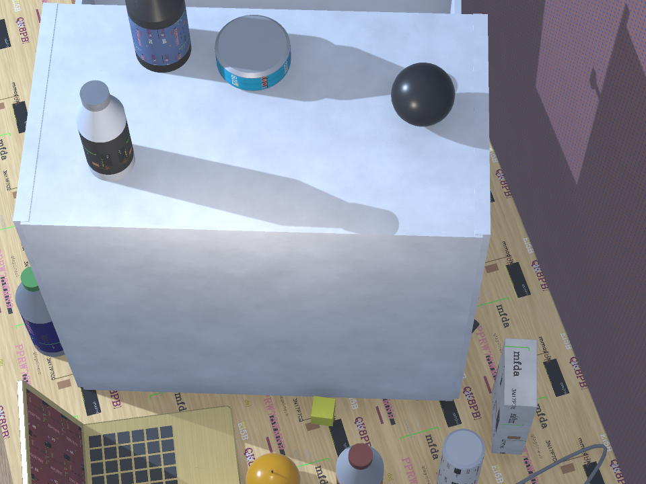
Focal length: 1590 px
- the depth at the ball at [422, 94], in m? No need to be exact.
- 1.7 m
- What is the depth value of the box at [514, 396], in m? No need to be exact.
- 2 m
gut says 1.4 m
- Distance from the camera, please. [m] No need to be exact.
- 2 m
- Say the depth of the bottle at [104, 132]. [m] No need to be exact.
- 1.7 m
